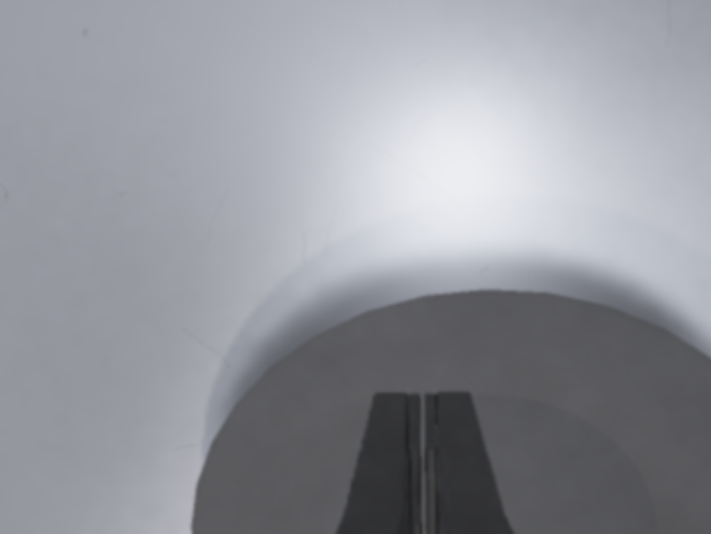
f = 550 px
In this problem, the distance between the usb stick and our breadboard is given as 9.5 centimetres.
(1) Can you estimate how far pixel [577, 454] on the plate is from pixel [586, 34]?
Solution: 17.5 centimetres
